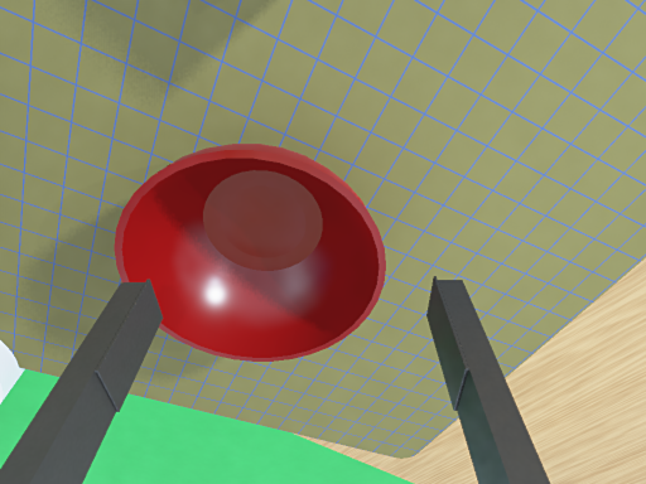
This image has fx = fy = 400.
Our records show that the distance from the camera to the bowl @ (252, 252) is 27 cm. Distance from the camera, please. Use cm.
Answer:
27 centimeters
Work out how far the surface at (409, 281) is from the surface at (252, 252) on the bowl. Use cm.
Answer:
Around 11.5 centimeters
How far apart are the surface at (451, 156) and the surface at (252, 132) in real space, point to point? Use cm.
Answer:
Around 11.7 centimeters
